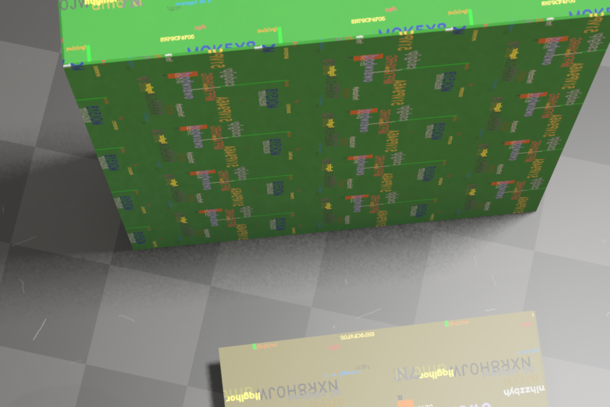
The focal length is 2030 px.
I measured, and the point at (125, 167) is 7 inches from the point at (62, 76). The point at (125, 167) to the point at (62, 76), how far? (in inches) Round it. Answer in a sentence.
The vector from the point at (125, 167) to the point at (62, 76) has a length of 7 inches.
